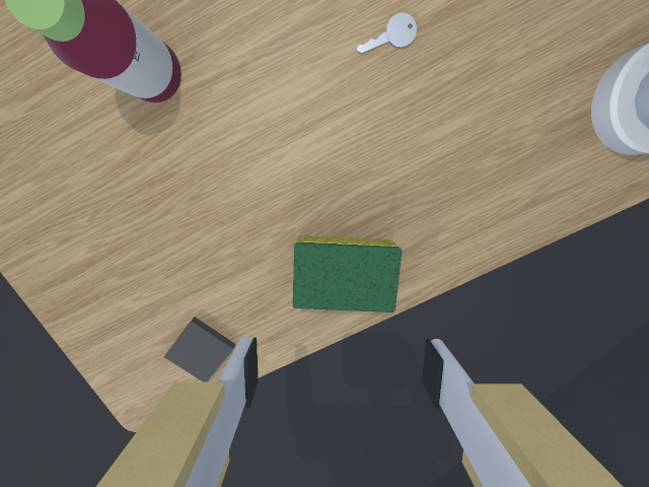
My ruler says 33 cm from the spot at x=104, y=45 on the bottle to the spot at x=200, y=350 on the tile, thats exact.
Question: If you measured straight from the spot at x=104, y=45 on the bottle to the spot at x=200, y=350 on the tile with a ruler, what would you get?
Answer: 33 cm

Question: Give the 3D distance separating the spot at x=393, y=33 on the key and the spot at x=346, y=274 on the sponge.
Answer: 26.2 cm

